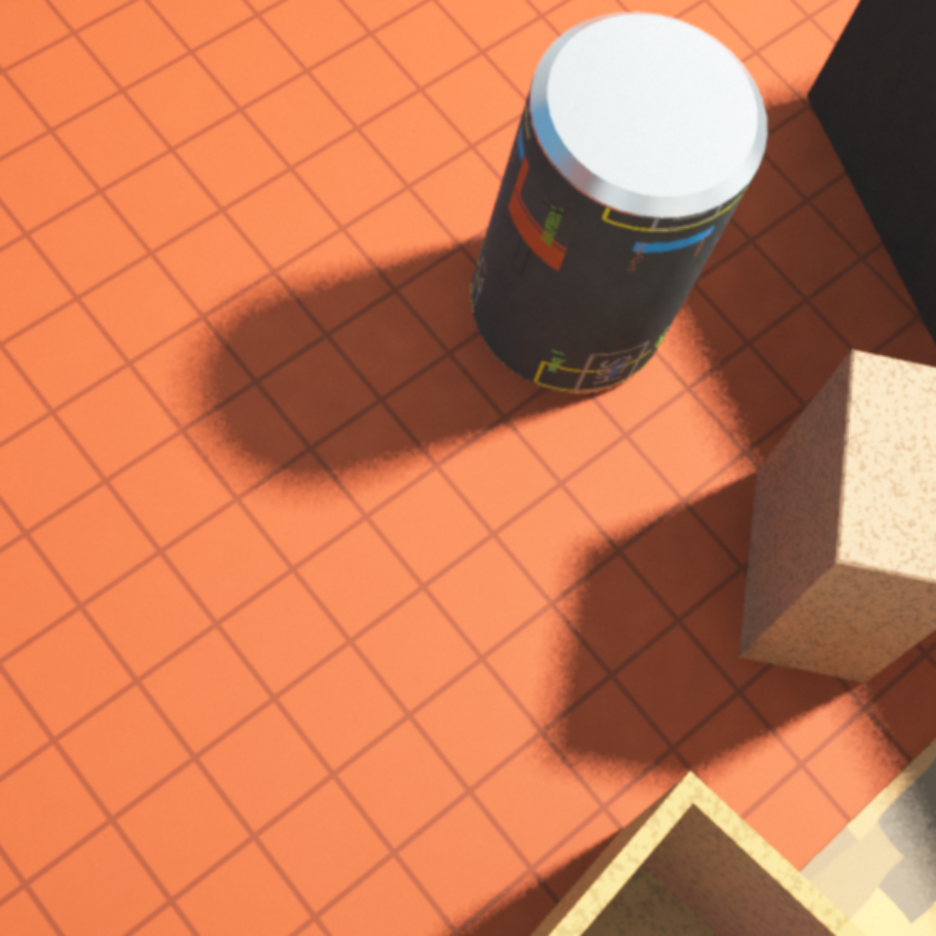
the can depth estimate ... 45.7 centimetres.
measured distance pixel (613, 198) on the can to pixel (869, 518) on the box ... 10.8 centimetres.
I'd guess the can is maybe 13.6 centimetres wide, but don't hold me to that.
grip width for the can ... 6.2 centimetres.
